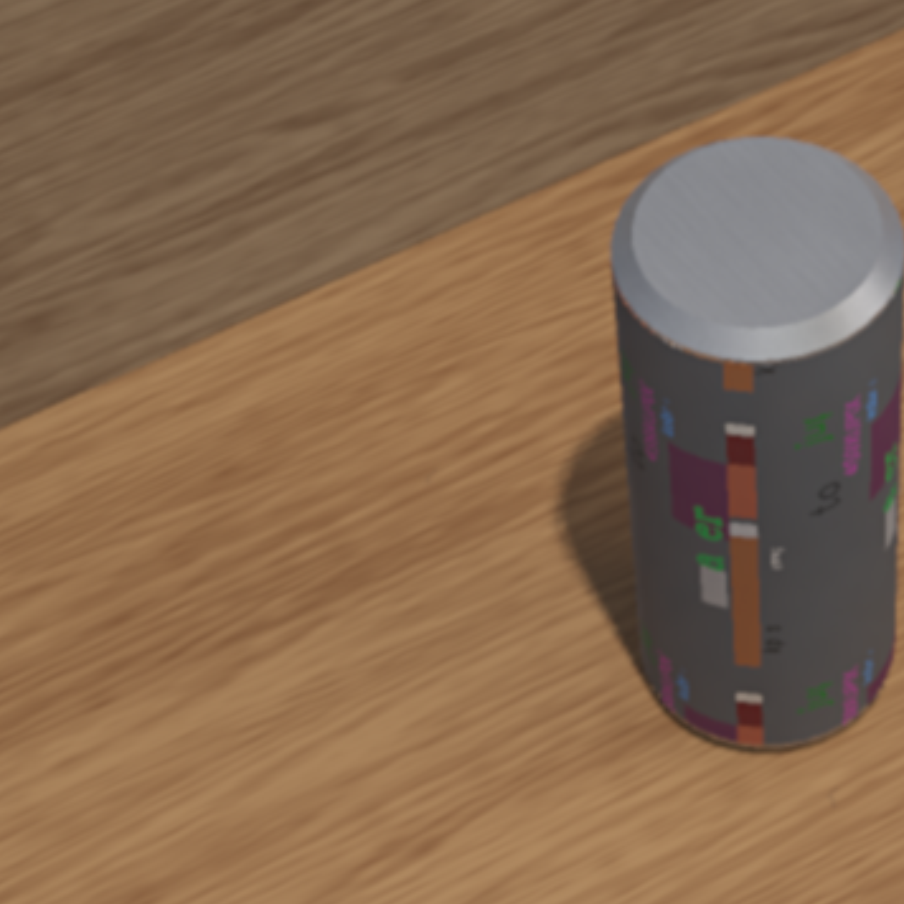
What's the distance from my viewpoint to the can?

636mm.

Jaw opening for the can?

51mm.

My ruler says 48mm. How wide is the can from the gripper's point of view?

48mm.

